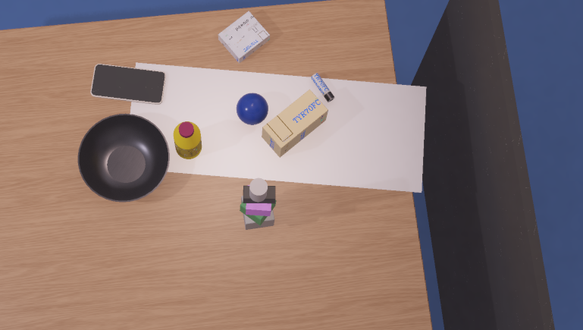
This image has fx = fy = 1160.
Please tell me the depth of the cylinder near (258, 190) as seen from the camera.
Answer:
About 2.15 m.
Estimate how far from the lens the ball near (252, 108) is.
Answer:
About 2.38 m.
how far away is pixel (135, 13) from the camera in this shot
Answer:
About 3.26 m.
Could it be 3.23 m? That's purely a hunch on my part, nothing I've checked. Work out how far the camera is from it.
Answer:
About 3.26 m.
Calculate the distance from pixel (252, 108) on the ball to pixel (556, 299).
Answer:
About 1.17 m.
